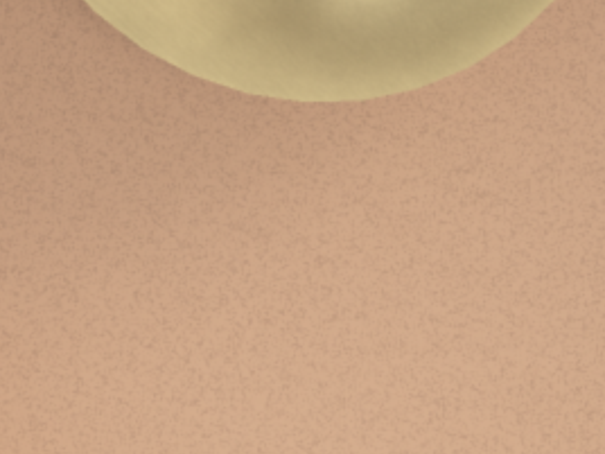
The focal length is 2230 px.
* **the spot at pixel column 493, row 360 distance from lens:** 0.76 meters
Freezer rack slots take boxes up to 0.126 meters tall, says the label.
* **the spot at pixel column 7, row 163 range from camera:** 0.761 meters
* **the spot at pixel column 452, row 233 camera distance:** 0.767 meters
